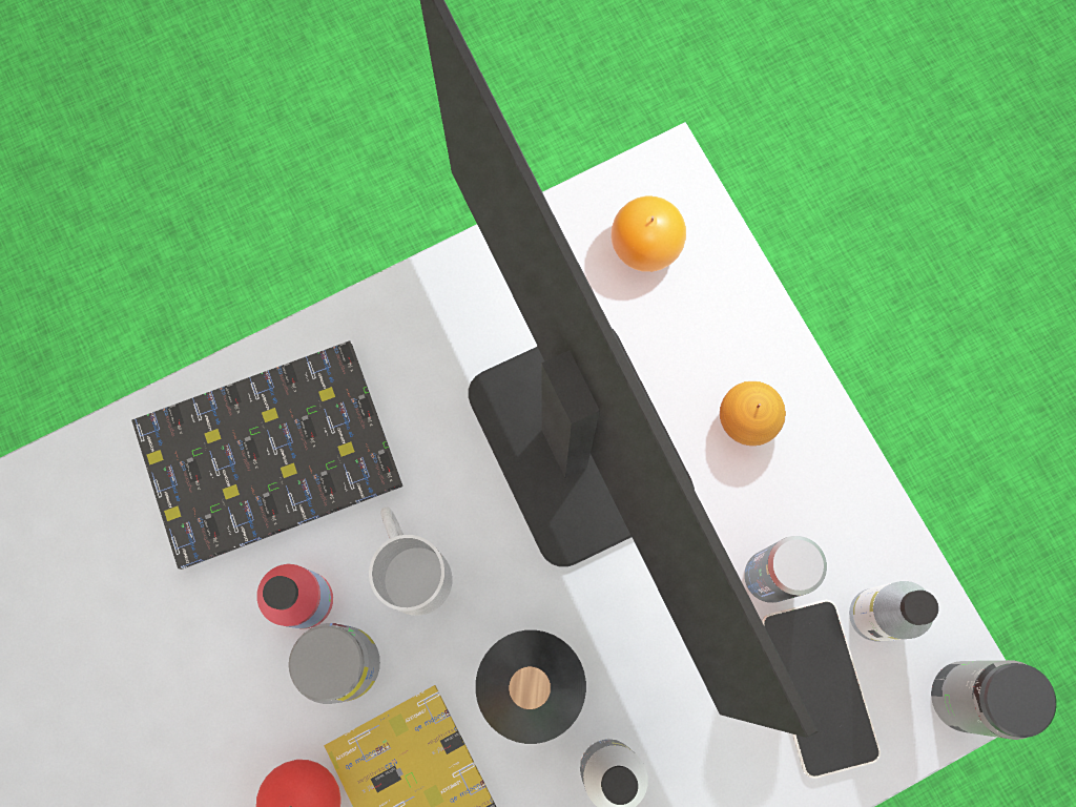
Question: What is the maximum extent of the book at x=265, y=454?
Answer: The longest visible dimension of the book at x=265, y=454 is 23.7cm.

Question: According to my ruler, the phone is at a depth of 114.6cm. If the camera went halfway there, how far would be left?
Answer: It works out to 57.3cm.

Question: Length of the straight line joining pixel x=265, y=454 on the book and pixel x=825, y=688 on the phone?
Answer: The distance from pixel x=265, y=454 on the book to pixel x=825, y=688 on the phone is 60.4cm.

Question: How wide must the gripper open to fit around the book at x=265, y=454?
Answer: Edge to edge, the book at x=265, y=454 spans 16.2cm.

